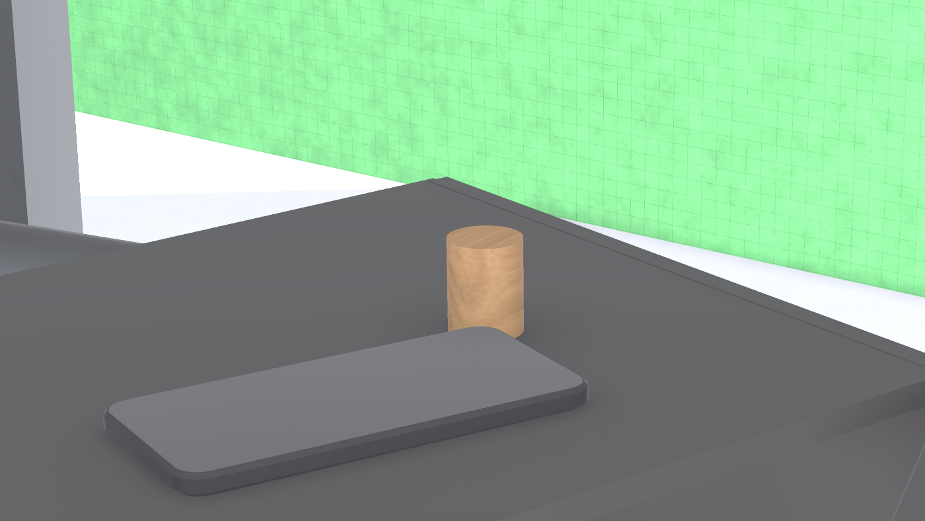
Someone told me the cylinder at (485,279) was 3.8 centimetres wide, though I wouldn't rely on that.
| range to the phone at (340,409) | 83.6 centimetres |
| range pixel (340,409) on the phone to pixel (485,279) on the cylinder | 10 centimetres |
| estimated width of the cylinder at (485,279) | 2.8 centimetres |
